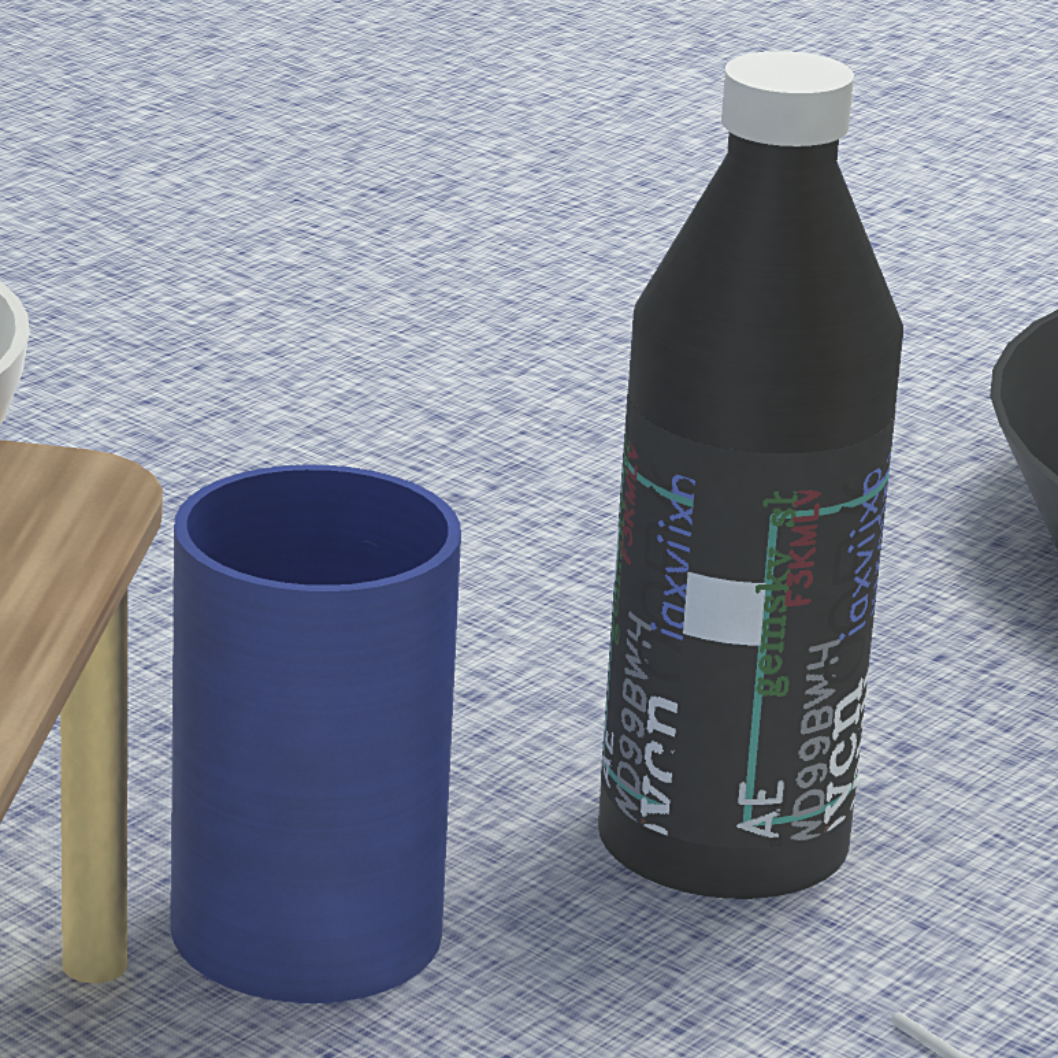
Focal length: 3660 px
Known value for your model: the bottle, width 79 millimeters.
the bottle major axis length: 263 millimeters
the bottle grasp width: 79 millimeters
